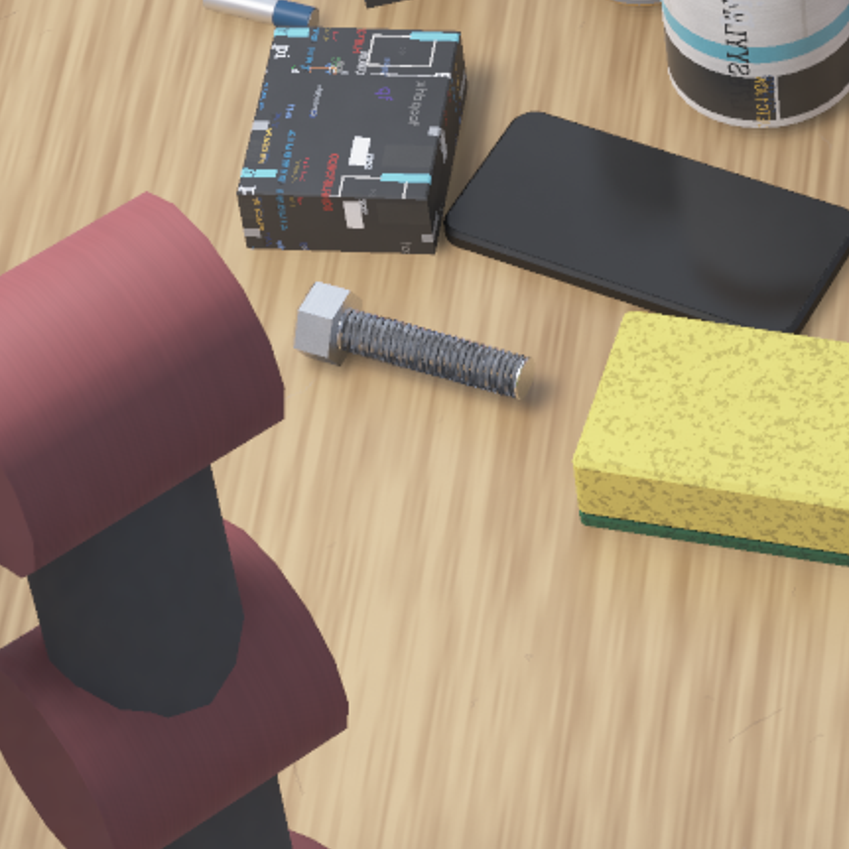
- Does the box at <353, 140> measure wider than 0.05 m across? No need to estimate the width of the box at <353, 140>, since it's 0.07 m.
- yep
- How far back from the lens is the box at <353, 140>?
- ~1.68 m
